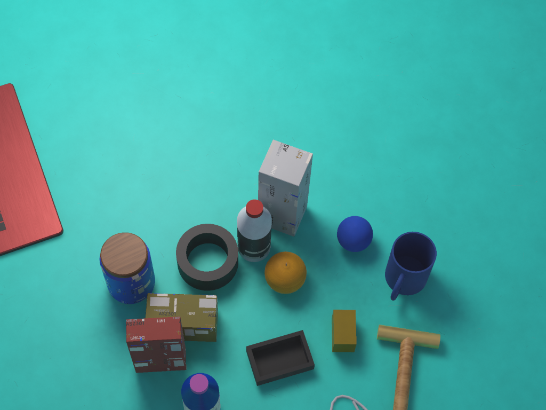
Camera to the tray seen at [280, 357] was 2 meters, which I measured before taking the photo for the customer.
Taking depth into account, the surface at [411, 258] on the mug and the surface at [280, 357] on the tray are 0.32 meters apart.
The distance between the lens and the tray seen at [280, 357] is 2 meters.
